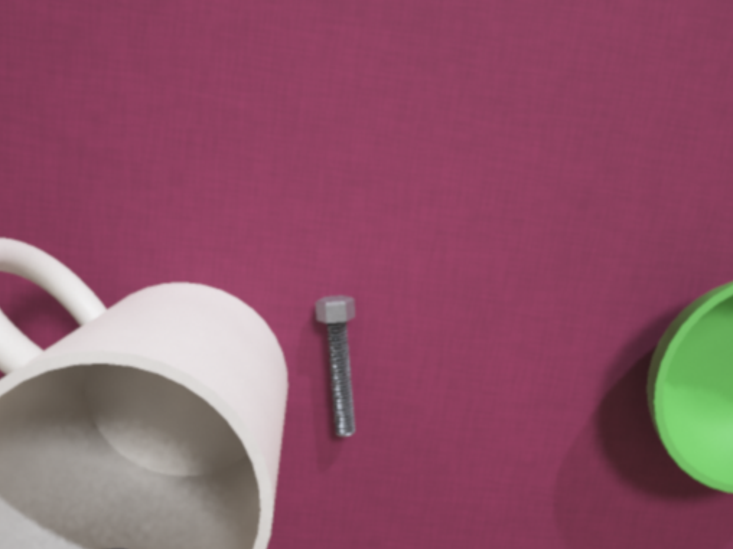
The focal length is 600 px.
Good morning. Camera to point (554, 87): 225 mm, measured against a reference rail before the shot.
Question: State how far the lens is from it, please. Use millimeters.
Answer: Depth: 225 mm.

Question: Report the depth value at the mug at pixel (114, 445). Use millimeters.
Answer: Depth: 228 mm.

